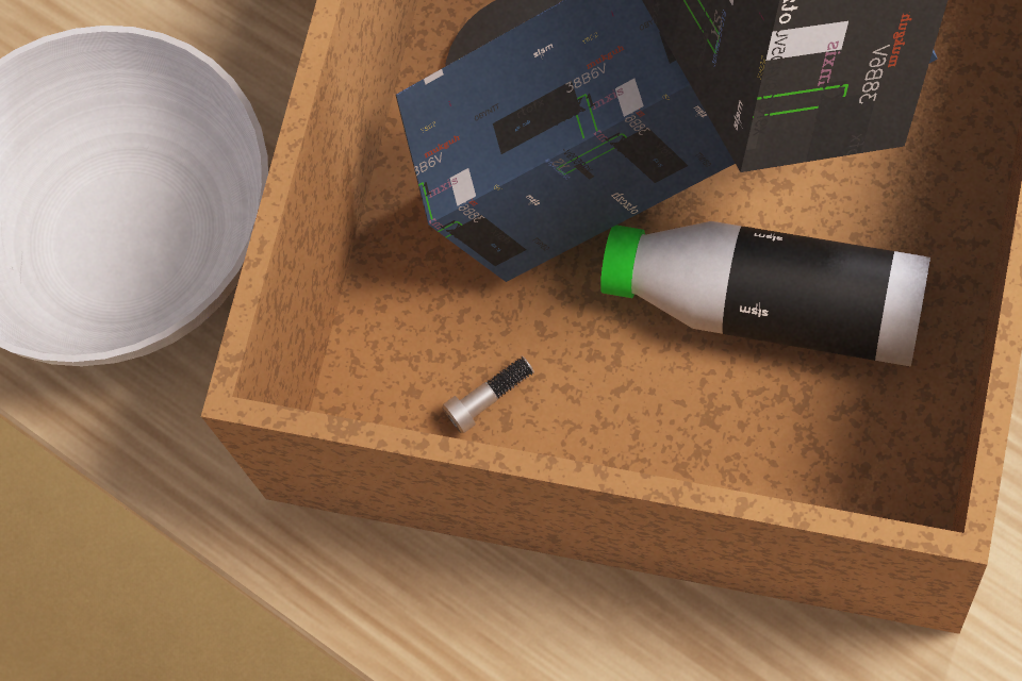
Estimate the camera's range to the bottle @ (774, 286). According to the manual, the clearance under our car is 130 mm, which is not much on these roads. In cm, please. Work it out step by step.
True size ≈ 4.6 cm
Endpoints: (753, 338), (771, 231)
Size in the image = √((771 - 753)² + (338 - 231)²) = 109 px
Focal length ≈ 2220 px
Distance from the camera = focal length × true size / size in the image = 2220 × 4.6 / 109 = 93.7 cm
